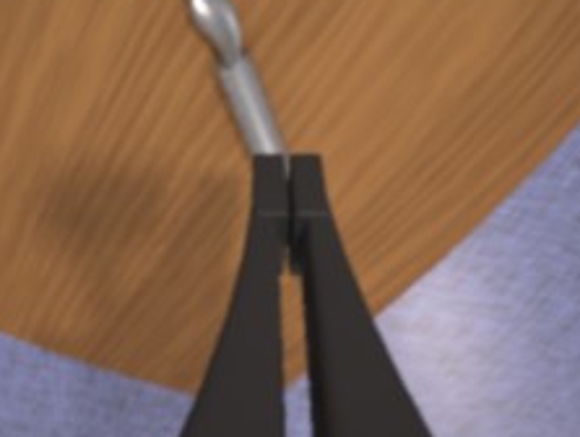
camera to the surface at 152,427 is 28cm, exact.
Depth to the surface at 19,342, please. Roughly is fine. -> The camera is 22cm from the surface at 19,342.
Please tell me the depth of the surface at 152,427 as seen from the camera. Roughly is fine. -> I'll go with the given 28cm.
